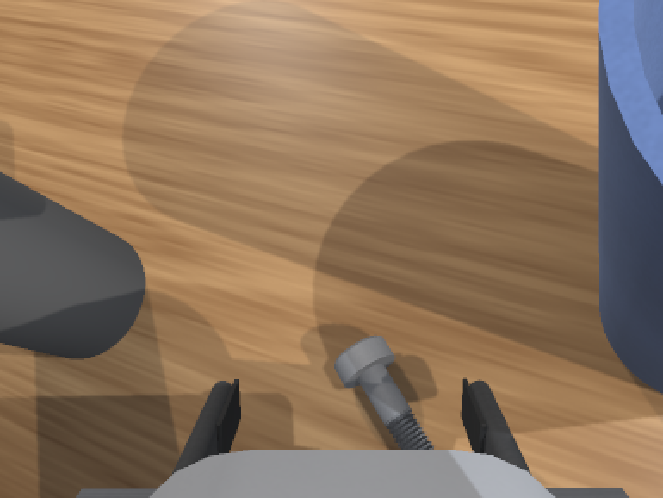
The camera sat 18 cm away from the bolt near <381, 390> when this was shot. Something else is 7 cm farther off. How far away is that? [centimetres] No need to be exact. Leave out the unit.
25
